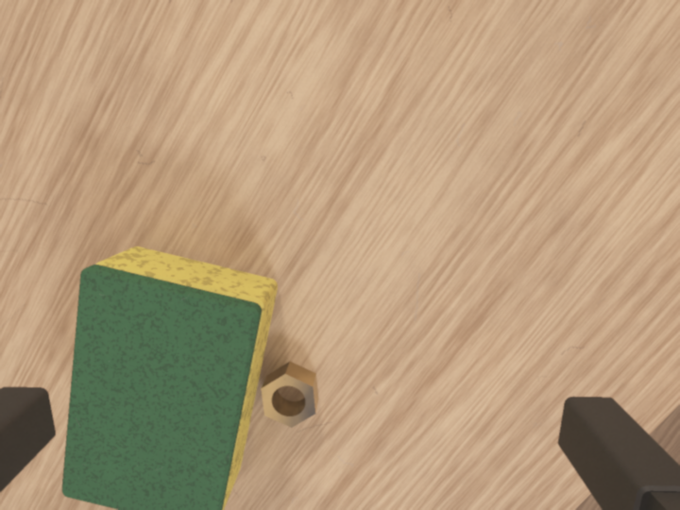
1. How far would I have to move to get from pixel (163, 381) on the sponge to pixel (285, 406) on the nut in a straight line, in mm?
50mm.
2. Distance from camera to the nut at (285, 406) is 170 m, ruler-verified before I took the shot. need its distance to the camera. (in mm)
That 170 m doesn't fit this picture. I'd estimate 172mm.
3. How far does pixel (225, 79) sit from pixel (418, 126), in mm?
66mm.
